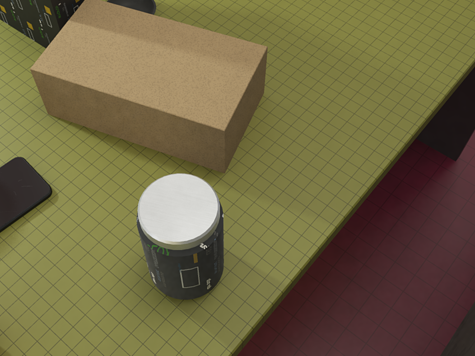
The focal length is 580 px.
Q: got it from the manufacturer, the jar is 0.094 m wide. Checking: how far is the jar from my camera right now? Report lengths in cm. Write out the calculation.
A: True span ≈ 9.4 cm (as stated)
Endpoints: (140, 237), (223, 235)
Span in pixels = √((223 − 140)² + (237 − 235)²) = 83 px
Distance = focal length × true span ÷ span in pixels = 580 × 9.4 ÷ 83 = 65.7 cm
